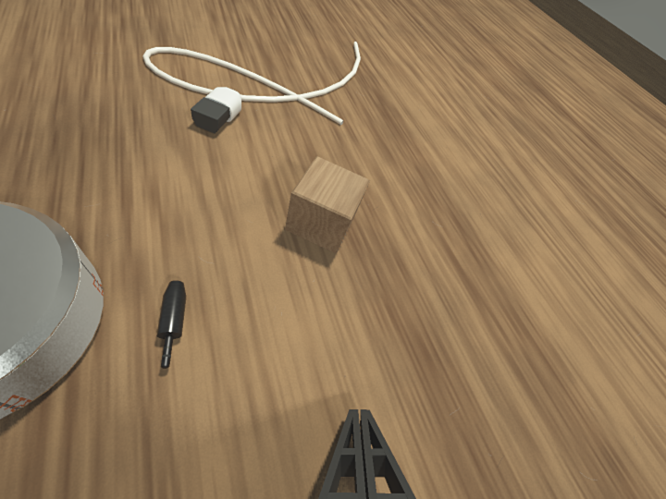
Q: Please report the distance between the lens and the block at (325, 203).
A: 170 mm.
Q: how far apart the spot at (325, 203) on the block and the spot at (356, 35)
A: 301 mm.
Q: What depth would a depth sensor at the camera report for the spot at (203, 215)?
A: 190 mm.
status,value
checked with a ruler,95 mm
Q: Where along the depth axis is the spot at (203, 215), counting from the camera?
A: 95 mm.
